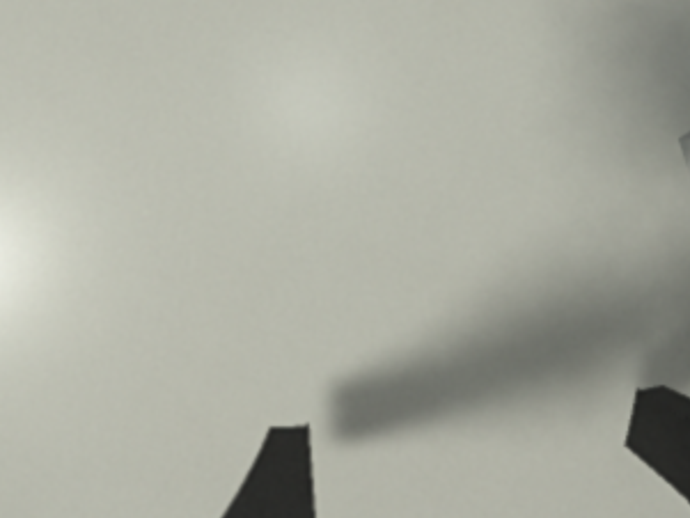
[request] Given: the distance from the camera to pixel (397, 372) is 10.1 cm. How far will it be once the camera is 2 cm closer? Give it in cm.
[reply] 8.1 cm
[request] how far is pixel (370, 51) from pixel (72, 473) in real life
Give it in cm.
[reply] 11.2 cm
